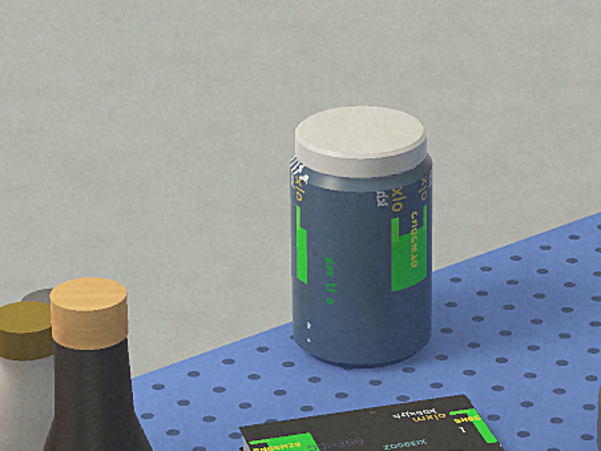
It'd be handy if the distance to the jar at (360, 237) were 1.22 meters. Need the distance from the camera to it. around 1.48 meters
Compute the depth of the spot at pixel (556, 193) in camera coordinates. around 3.45 meters
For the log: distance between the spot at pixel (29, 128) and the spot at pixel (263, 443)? around 2.28 meters
